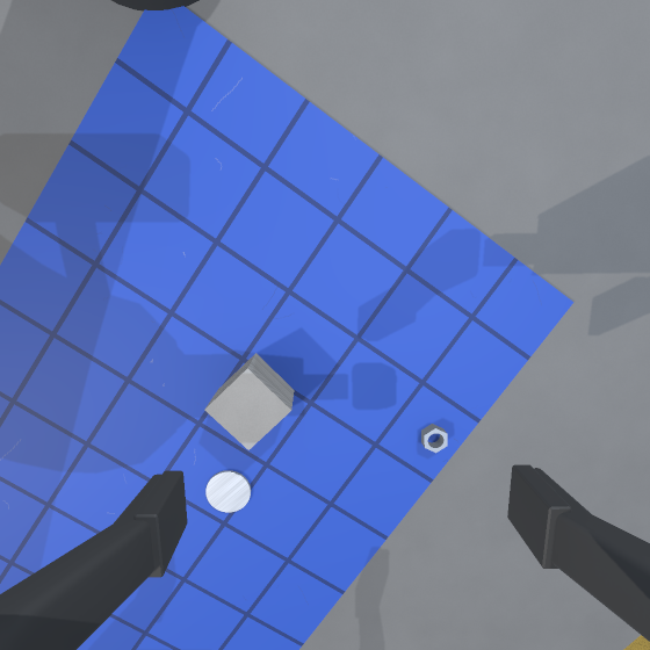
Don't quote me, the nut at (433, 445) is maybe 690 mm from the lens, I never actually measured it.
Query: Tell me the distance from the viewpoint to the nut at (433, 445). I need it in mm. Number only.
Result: 231
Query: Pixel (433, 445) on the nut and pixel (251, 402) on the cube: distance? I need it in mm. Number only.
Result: 108
